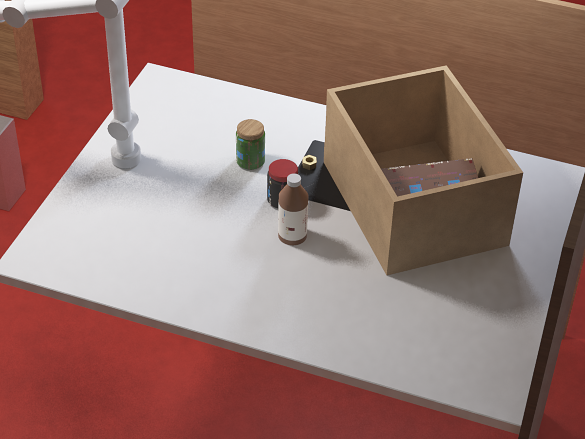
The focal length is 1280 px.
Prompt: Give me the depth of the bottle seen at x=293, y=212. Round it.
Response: About 2.8 m

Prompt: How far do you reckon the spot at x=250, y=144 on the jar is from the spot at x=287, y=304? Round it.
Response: About 0.4 m

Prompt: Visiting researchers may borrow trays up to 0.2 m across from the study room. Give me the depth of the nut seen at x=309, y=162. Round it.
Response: About 3 m

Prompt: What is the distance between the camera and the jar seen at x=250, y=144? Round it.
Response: About 3 m

